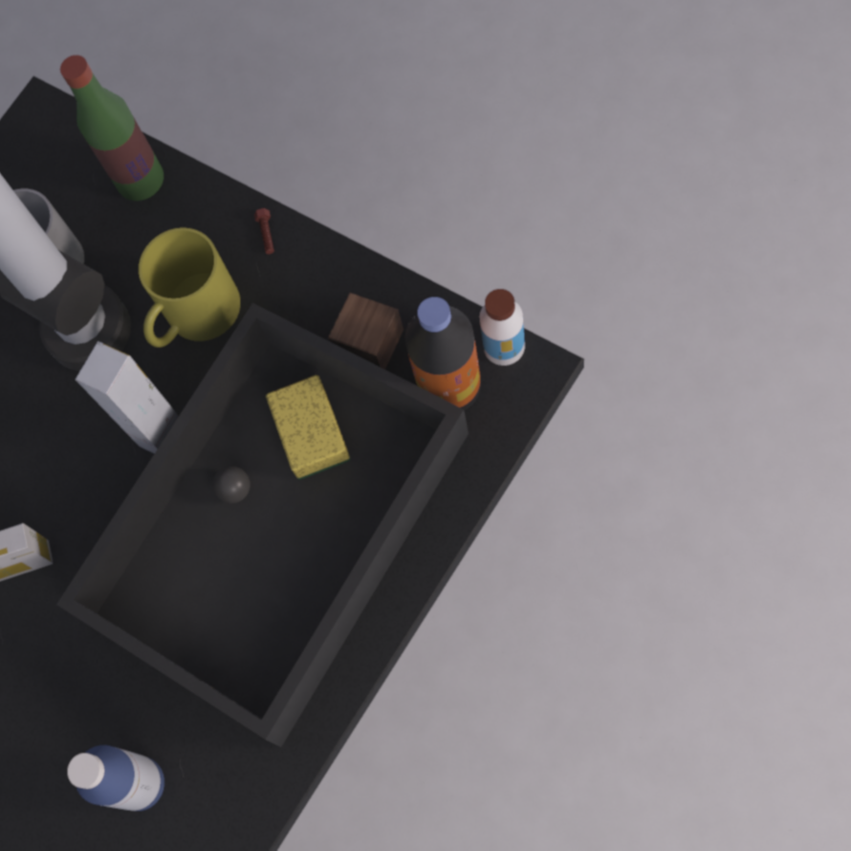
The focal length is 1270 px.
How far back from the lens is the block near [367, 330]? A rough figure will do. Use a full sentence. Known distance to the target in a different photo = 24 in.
The range from the camera to the block near [367, 330] is 53 in.
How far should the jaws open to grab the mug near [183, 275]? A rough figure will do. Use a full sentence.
For the mug near [183, 275], the width is 4 in.
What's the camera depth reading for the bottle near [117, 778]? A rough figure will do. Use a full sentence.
The distance between the lens and the bottle near [117, 778] is 46 in.
